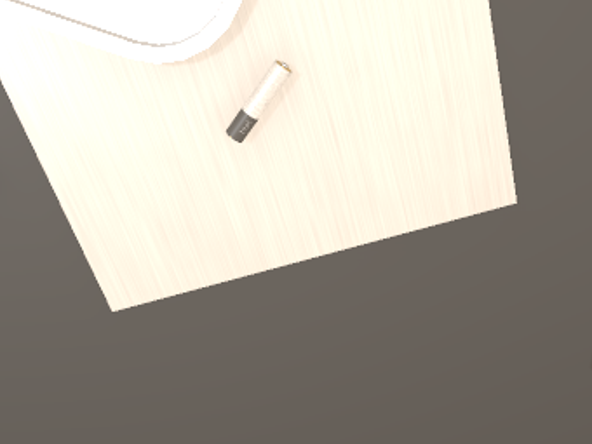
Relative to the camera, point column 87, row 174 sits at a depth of 377 mm.
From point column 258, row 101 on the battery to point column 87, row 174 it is 103 mm.
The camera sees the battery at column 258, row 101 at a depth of 357 mm.
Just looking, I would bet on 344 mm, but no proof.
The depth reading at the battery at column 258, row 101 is 357 mm.
